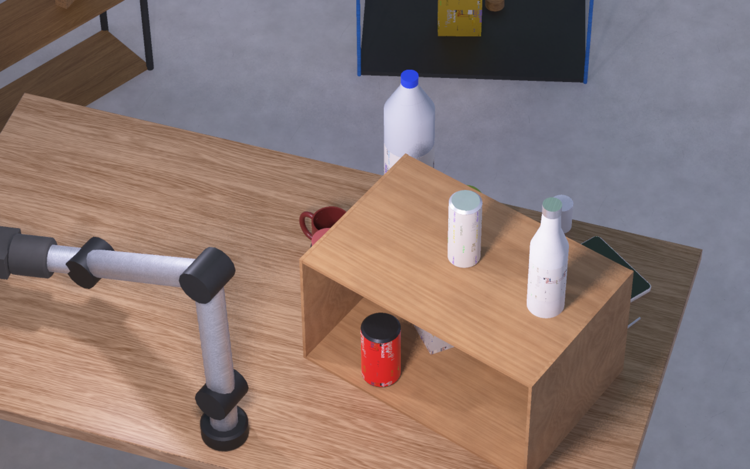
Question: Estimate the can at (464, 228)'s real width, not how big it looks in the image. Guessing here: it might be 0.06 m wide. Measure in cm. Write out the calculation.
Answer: Distance ≈ 394.8 cm
Endpoints: (448, 228), (481, 229)
Apparent size = √((481 − 448)² + (229 − 228)²) = 33 px
Focal length ≈ 2490 px
True size = distance × apparent size ÷ focal length = 394.8 × 33 ÷ 2490 = 5.2 cm
